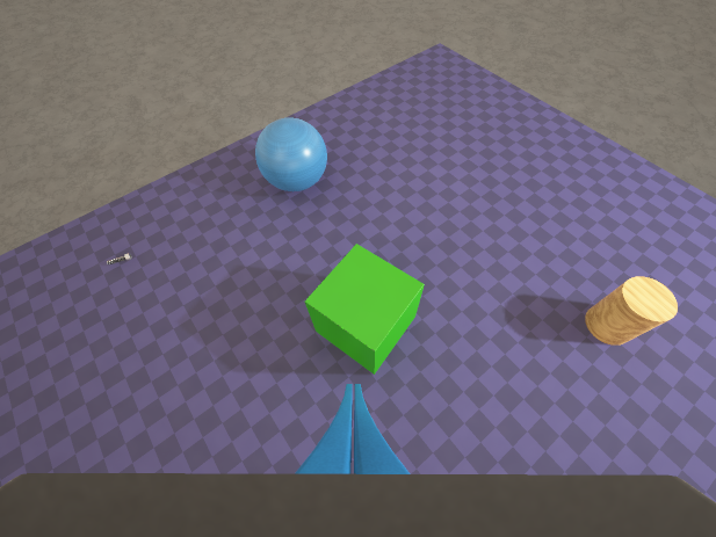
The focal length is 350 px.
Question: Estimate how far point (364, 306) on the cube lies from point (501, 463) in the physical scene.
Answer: 13.5 centimeters

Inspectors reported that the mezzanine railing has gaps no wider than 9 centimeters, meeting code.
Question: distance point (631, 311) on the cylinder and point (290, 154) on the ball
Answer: 27.8 centimeters

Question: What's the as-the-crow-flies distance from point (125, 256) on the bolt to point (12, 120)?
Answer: 175 centimeters

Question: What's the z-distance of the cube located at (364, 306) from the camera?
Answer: 22.4 centimeters

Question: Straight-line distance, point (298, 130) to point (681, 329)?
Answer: 34.5 centimeters

